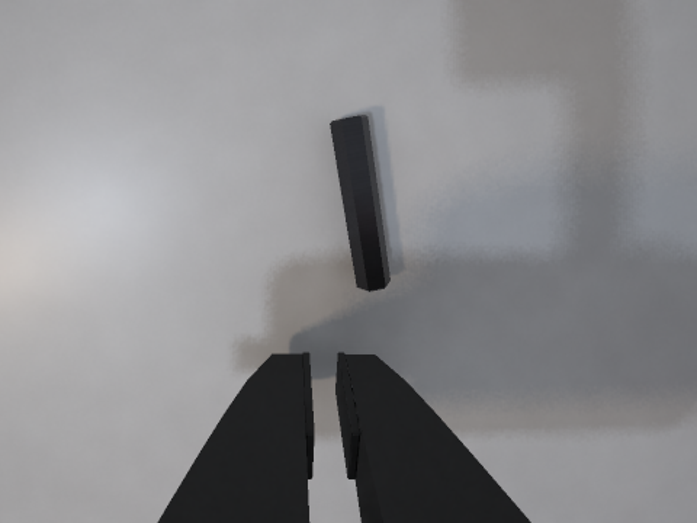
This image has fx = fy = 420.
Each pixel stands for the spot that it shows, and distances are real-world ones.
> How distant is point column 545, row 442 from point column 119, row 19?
about 0.178 m
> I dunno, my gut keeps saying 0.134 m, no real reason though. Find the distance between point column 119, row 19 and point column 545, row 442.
about 0.178 m
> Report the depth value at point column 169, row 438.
about 0.128 m
